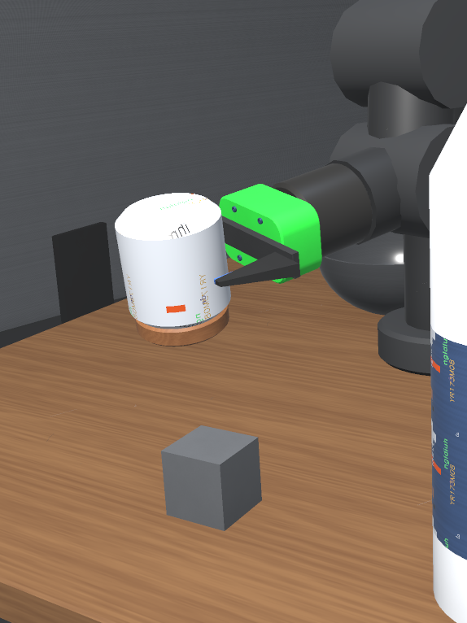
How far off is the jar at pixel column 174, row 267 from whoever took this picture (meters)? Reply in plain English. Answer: The camera is 0.654 m from the jar at pixel column 174, row 267.
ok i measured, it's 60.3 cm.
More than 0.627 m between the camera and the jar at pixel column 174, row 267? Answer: No.
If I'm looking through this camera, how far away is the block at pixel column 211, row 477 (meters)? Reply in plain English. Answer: Depth: 0.554 m.
